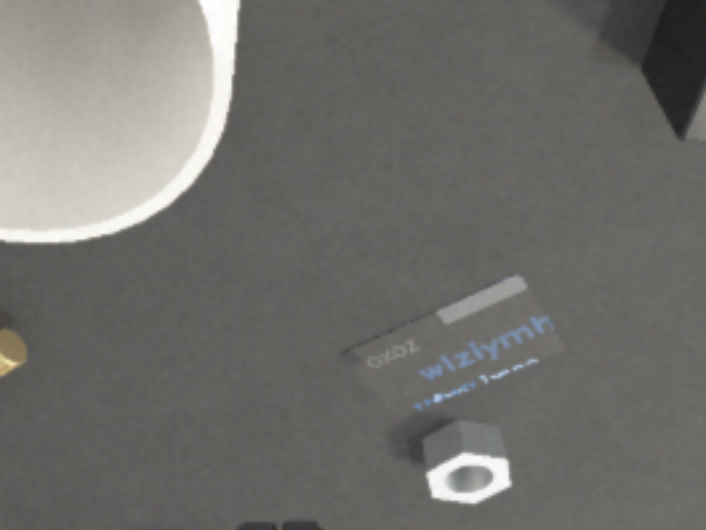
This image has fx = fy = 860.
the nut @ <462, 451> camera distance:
39.7 centimeters
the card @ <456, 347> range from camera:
37.5 centimeters
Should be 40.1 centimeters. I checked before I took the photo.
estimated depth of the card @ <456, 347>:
40.1 centimeters
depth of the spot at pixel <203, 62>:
21.1 centimeters
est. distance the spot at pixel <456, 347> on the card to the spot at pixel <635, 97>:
14 centimeters
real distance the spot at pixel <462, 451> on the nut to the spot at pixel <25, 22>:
27.8 centimeters
